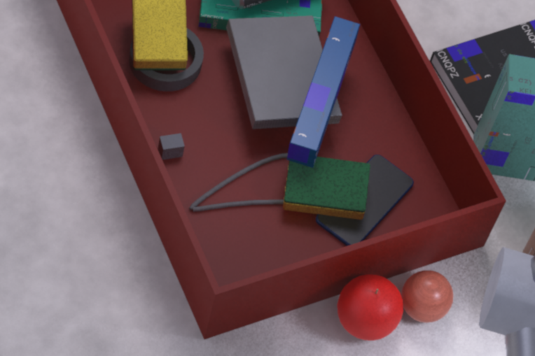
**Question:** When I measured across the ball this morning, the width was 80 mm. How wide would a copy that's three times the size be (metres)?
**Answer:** 0.24 meters

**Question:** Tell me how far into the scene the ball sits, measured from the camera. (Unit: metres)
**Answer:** 2.69 meters

